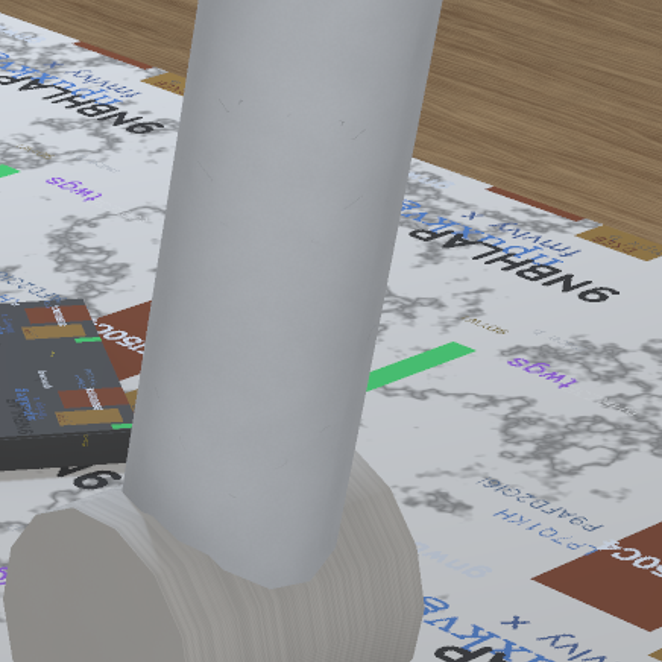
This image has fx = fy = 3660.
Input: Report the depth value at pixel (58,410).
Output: Around 59.5 inches.
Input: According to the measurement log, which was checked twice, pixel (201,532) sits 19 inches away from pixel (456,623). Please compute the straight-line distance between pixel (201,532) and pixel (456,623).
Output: 19 inches
